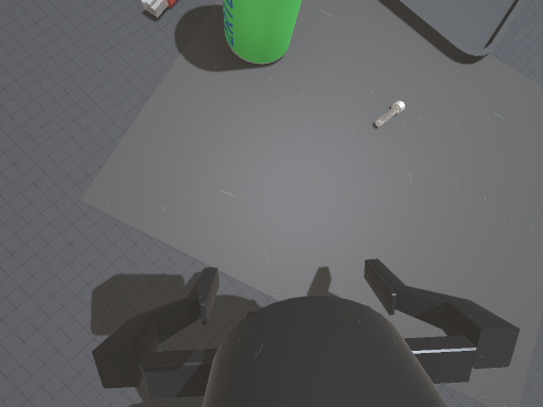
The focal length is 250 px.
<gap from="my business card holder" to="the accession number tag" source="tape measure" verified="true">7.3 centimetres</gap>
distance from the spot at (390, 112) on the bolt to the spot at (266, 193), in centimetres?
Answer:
roughly 12.3 centimetres
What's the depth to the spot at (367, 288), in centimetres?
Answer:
I'd say 18.7 centimetres.
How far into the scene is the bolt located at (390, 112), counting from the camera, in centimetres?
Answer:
20.2 centimetres from the camera.
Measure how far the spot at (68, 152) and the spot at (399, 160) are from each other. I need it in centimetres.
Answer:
Estimated: 25 centimetres.
